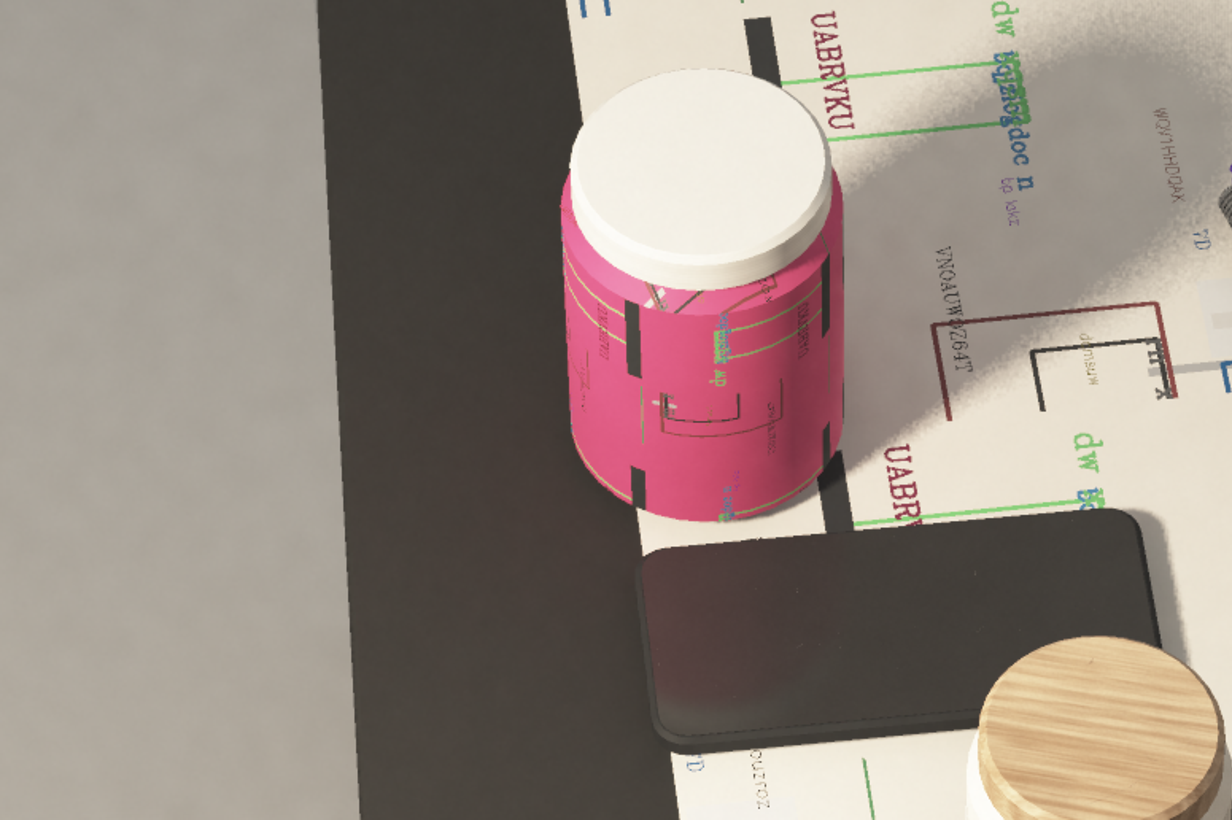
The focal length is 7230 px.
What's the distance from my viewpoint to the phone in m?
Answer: The depth is 2.08 meters.
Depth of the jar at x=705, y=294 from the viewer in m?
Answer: That's 2.04 meters.
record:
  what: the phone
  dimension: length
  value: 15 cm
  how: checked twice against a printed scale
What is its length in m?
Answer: 0.15 meters.
